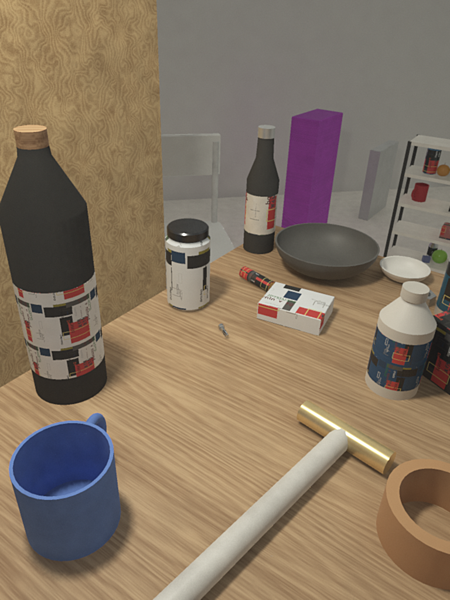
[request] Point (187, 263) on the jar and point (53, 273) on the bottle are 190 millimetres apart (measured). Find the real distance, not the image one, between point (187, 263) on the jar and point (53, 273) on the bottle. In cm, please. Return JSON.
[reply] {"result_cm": 19}
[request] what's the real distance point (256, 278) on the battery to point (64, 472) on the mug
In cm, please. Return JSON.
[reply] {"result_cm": 34}
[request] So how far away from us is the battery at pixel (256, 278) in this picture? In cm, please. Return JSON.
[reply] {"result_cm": 62.6}
